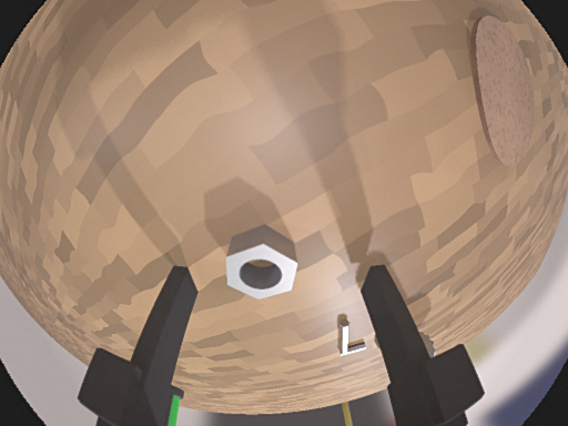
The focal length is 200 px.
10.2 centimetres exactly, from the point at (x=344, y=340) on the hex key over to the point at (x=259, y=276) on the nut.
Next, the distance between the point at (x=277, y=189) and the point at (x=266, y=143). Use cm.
1.9
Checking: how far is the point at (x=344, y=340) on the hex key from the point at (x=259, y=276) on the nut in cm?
10.2
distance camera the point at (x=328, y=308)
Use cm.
11.9
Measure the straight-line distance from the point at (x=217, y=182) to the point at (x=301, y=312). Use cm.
9.6
